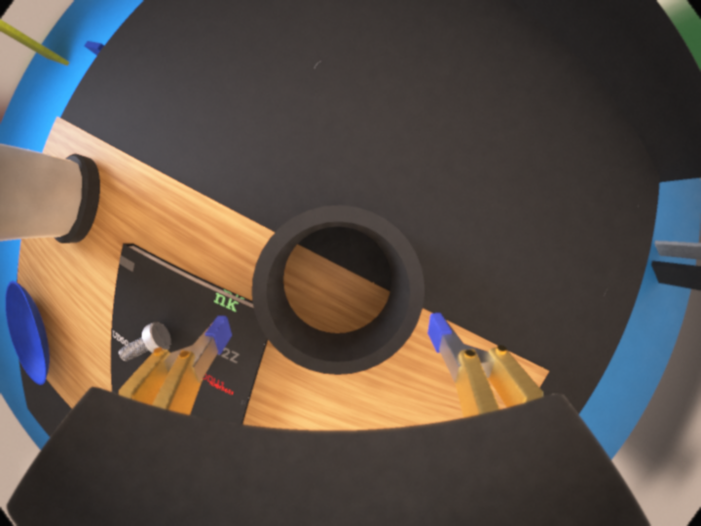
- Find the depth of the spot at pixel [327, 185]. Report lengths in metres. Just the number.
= 0.179
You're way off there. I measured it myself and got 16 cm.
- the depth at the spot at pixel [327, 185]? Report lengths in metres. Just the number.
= 0.16
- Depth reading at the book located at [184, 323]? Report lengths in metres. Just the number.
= 0.148
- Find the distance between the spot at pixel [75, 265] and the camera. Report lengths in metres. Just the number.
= 0.15
